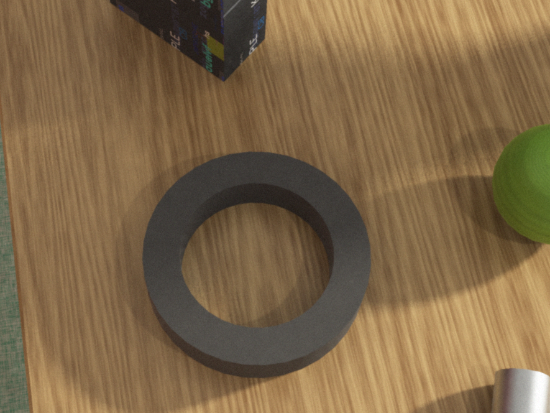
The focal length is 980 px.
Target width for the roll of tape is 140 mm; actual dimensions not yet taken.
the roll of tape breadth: 111 mm
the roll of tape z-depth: 502 mm
